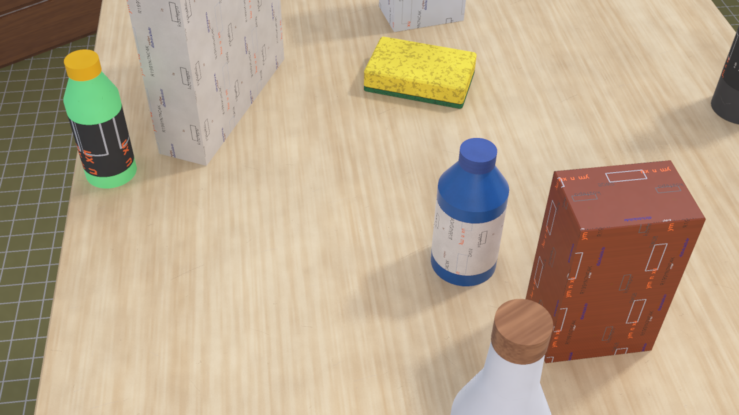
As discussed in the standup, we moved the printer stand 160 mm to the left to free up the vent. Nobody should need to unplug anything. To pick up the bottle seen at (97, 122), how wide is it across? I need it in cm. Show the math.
Depth ≈ 79.5 cm
Edges: (70, 125), (123, 112)
Size in the image = √((123 − 70)² + (125 − 112)²) = 55 px
Focal length ≈ 860 px
True size = depth × size in the image ÷ focal length = 79.5 × 55 ÷ 860 = 5.1 cm
